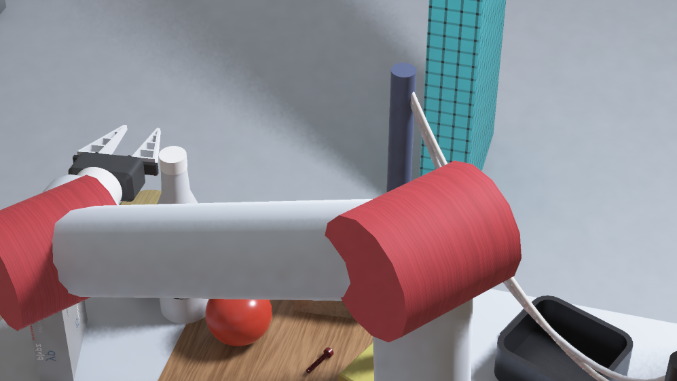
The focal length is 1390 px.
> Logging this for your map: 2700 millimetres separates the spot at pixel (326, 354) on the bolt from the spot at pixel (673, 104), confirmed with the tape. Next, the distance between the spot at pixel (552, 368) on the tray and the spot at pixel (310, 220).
801 millimetres
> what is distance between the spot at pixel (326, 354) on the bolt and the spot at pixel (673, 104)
2700 millimetres
